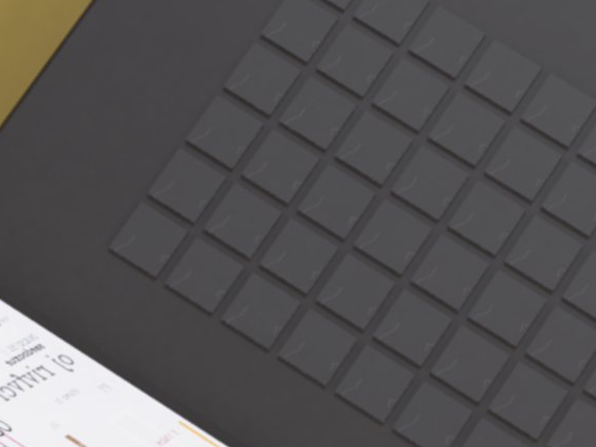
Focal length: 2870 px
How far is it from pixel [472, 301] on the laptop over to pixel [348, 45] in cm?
About 8.4 centimeters apart.

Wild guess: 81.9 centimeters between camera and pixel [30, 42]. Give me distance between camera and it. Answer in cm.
83.8 centimeters from the camera.

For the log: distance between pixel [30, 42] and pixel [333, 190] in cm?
Estimated: 10.3 centimeters.

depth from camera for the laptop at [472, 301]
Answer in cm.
It's 79.6 centimeters away.

